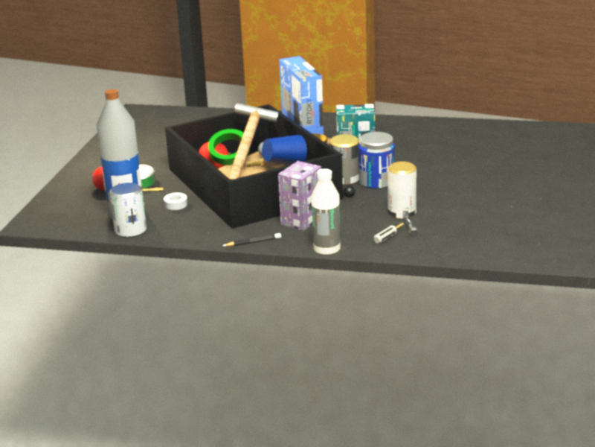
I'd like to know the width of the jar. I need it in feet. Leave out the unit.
0.3
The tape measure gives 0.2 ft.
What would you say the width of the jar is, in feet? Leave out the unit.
0.2
